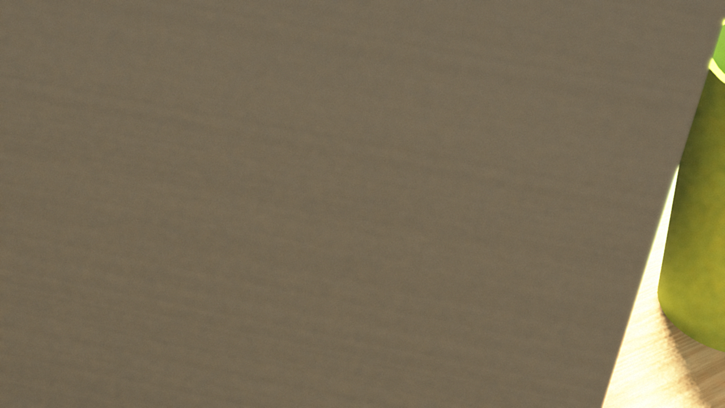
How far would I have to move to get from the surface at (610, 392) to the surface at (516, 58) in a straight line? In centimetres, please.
23.2 cm.

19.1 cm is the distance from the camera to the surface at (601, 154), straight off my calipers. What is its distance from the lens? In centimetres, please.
19.1 cm.

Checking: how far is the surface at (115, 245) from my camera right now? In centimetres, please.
22.6 cm.

